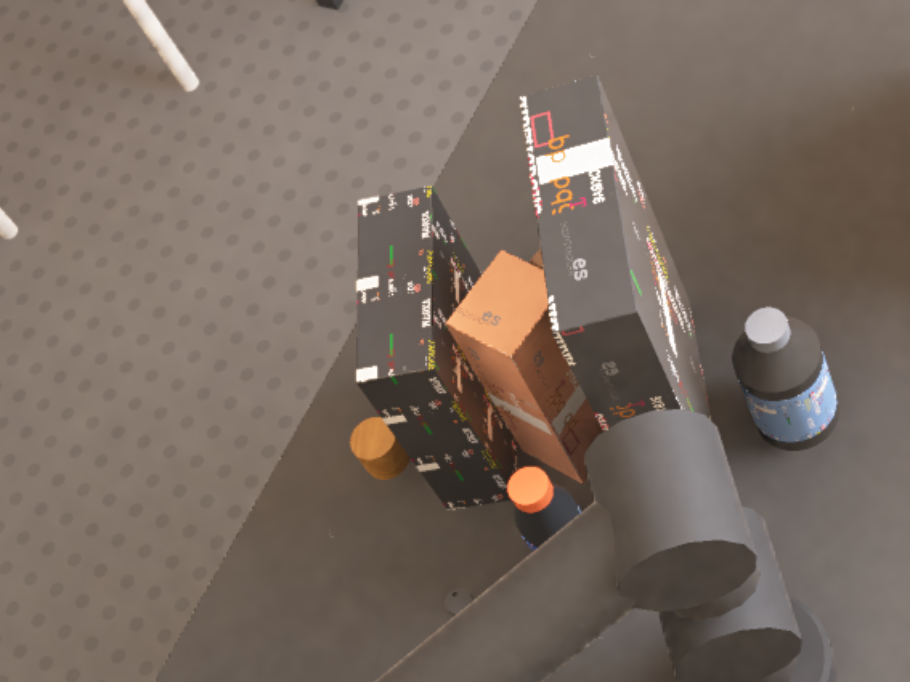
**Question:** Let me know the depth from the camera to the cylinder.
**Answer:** 1.57 m.

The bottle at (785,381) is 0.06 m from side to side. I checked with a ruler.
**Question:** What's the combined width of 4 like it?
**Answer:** 0.24 m.

